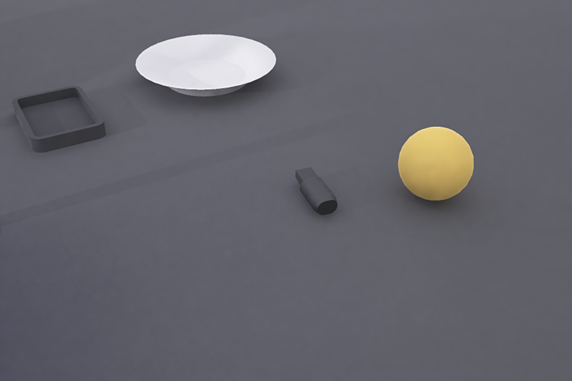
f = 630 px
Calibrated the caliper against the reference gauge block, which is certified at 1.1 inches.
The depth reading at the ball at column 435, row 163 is 17 inches.
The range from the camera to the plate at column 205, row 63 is 26 inches.
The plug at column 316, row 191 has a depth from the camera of 18 inches.
